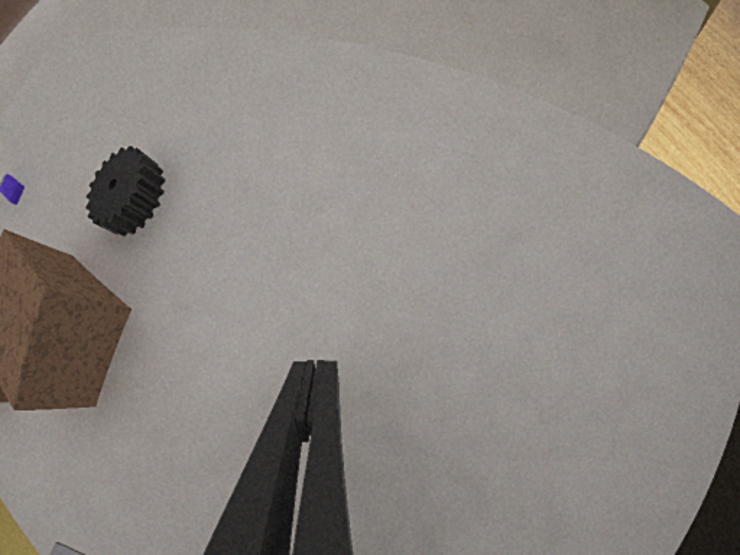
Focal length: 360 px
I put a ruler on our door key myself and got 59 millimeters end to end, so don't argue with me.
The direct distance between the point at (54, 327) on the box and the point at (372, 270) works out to 134 millimeters.
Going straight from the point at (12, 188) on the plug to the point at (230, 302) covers 247 millimeters.
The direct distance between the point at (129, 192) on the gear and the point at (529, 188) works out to 180 millimeters.
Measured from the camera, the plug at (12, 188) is 183 millimeters away.
